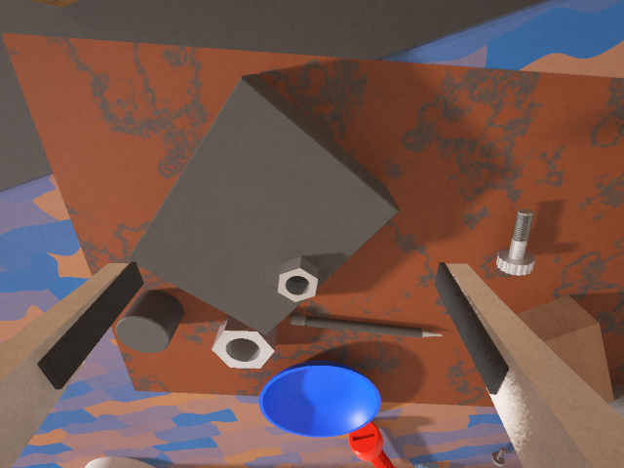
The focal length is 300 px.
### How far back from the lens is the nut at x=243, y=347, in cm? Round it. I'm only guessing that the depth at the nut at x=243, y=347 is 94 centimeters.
around 23 centimeters

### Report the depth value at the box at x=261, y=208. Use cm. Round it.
around 14 centimeters

